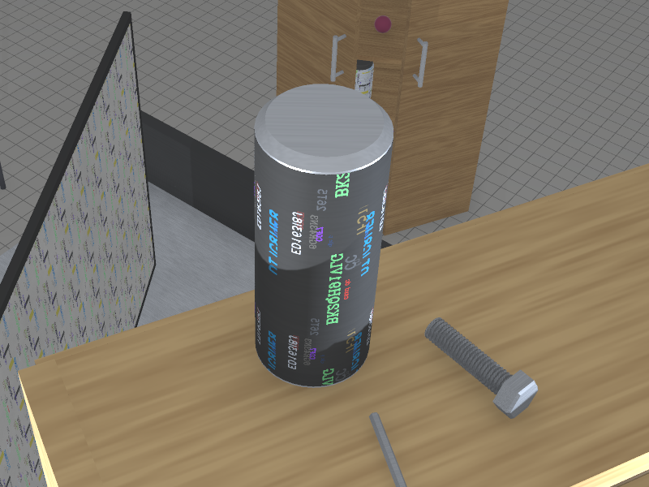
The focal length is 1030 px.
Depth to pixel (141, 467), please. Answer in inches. approx. 17.1 inches
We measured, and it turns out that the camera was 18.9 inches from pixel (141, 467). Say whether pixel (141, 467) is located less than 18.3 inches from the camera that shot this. no
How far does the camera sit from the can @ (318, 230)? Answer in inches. approx. 17.2 inches
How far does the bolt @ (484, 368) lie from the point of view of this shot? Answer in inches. approx. 20.2 inches
